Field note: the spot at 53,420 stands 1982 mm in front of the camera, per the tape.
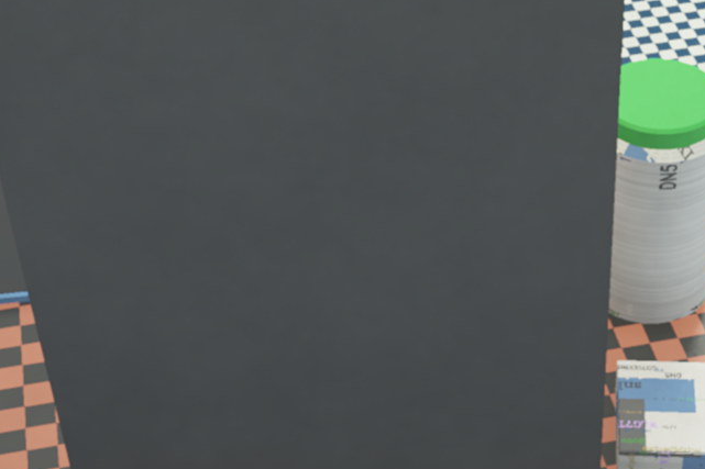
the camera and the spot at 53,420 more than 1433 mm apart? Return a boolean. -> true
